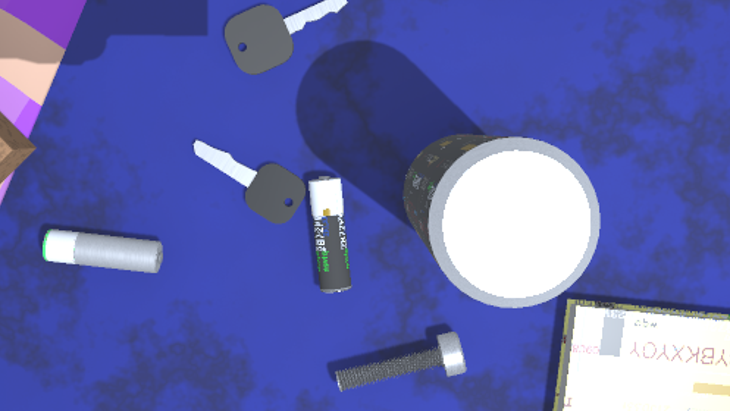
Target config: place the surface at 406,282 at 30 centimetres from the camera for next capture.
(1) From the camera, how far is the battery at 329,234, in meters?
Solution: The range from the camera to the battery at 329,234 is 0.39 m.
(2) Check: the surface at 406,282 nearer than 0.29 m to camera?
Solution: Nope
